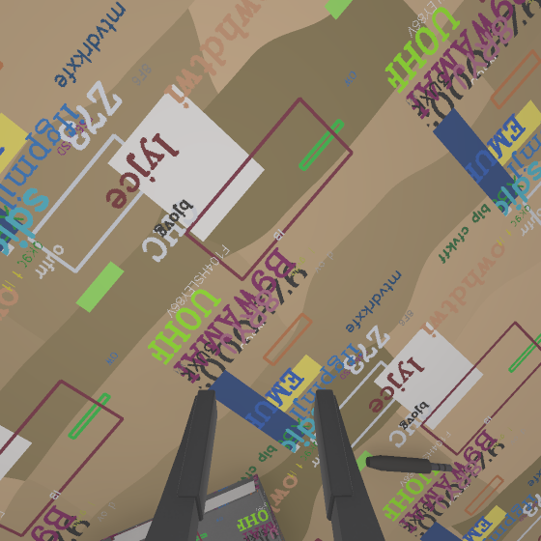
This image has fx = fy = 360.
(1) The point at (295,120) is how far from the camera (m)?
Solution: 0.142
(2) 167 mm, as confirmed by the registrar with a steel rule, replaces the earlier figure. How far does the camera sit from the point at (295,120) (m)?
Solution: 0.167
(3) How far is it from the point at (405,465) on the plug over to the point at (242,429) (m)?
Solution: 0.099
